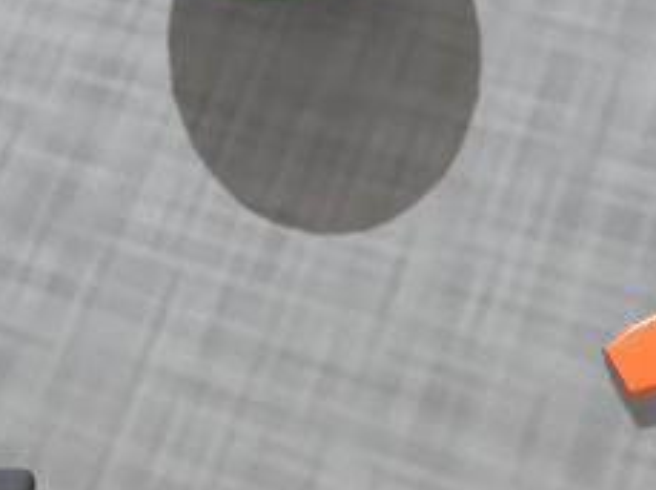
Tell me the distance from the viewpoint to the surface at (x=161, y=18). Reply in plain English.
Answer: Along the camera's viewing axis, the surface at (x=161, y=18) is 28.1 centimetres out.
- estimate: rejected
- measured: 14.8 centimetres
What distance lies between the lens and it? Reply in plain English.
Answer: The depth of the surface at (x=161, y=18) is 14.8 centimetres.
